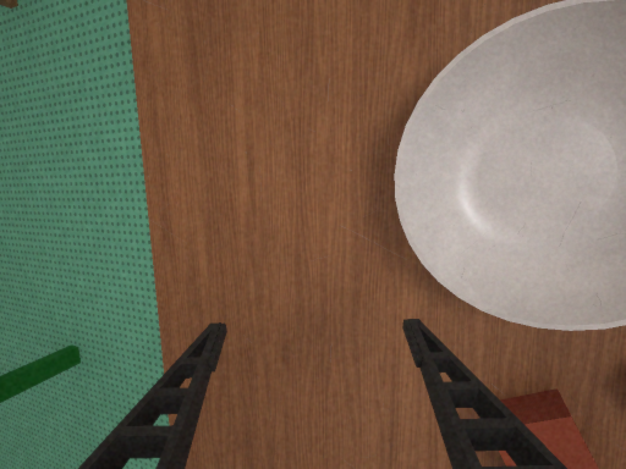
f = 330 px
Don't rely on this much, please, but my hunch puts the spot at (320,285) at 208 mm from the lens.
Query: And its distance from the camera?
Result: 282 mm
